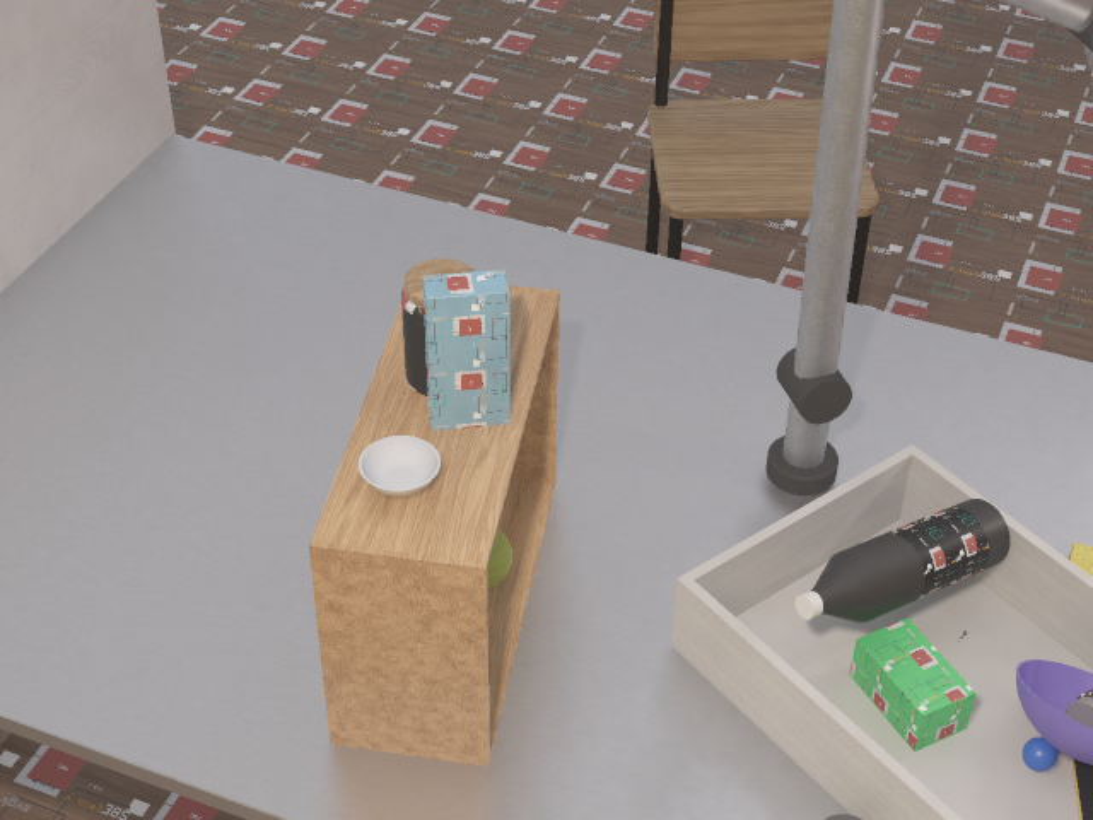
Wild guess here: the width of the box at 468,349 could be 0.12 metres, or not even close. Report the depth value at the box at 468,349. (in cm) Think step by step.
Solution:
Actual span: about 9.1 cm
Endpoints: (425, 351), (509, 348)
Apparent span = sqrt((509 - 425)^2 + (351 - 348)^2) = 84 px
Focal length: about 1760 px
Distance from the camera = focal length * actual span / apparent span = 1760 * 9.1 / 84 = 190.7 cm
